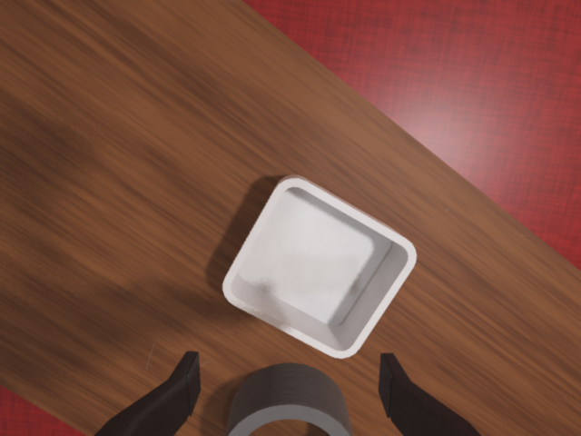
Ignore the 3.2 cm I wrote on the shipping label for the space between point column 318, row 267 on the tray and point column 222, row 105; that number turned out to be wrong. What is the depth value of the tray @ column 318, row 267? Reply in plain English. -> About 26.6 cm.
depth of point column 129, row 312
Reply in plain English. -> 27.6 cm.
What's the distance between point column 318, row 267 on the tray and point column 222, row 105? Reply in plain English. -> It comes to 13.8 cm.
